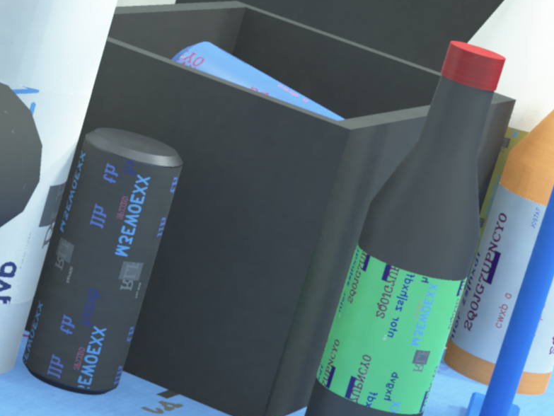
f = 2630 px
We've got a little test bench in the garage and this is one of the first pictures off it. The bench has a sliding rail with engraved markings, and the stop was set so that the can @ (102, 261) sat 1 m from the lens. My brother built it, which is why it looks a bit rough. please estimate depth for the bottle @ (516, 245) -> 1.2 m.
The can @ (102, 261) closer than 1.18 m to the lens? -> Yes.
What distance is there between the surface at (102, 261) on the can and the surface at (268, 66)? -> 0.28 m.
